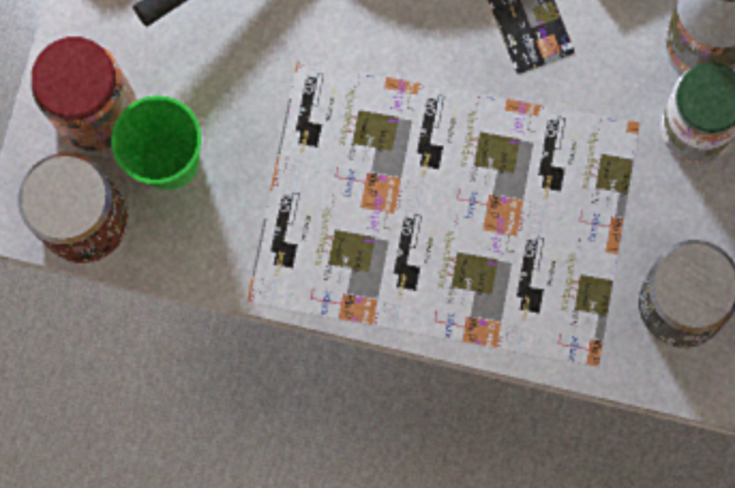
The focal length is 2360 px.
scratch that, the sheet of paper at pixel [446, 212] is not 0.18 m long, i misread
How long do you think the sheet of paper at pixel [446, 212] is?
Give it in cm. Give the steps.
Depth ≈ 198.6 cm
Edges: (273, 182), (619, 244)
Size in pixels = √((619 − 273)² + (244 − 182)²) = 352 px
Actual size = depth × size in pixels ÷ focal length = 198.6 × 352 ÷ 2360 = 29.6 cm
